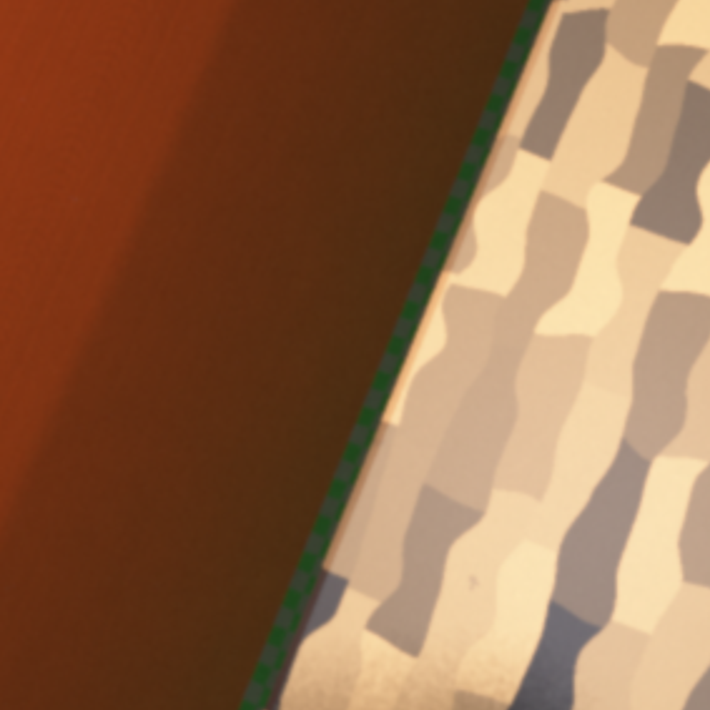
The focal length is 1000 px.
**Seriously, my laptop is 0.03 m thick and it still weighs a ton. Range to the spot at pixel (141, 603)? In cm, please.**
69.2 centimeters

